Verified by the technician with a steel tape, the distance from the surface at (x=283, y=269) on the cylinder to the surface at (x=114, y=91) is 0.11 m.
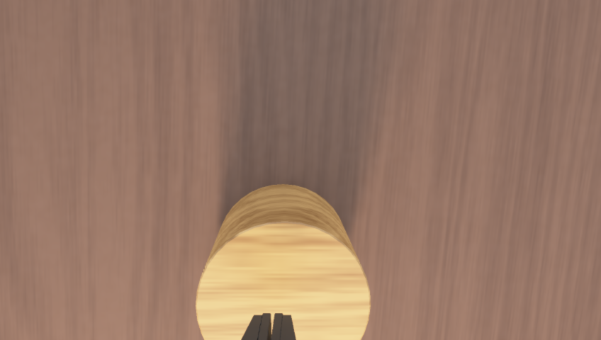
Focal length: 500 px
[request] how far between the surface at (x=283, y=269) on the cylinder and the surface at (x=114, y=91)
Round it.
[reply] 0.11 m.
